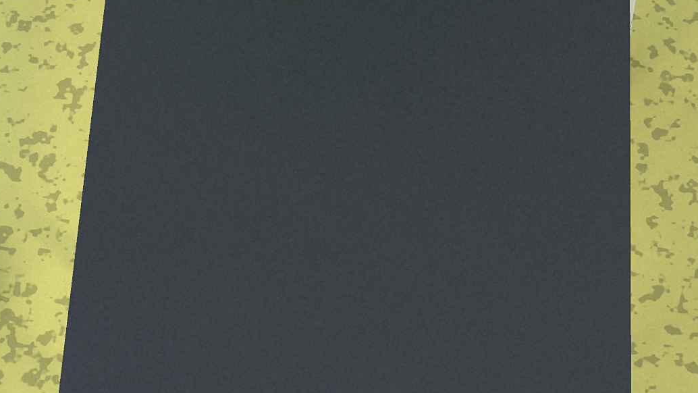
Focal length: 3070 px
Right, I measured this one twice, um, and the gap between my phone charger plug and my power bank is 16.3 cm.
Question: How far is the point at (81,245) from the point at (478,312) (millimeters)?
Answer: 124 mm

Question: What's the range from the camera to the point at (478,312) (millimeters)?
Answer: 929 mm

